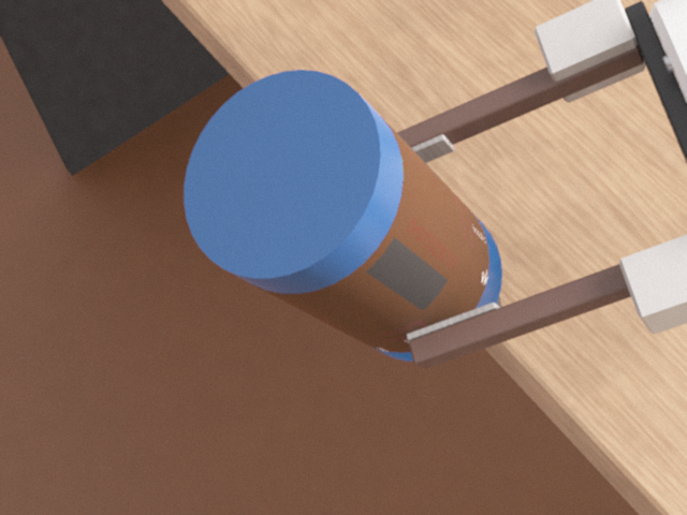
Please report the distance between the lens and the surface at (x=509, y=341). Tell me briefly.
The surface at (x=509, y=341) has a depth from the camera of 53 cm.
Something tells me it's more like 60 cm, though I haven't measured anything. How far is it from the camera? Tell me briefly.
Relative to the camera, the surface at (x=509, y=341) sits at a depth of 53 cm.
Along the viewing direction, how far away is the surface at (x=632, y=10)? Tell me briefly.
The distance between the lens and the surface at (x=632, y=10) is 30.3 cm.
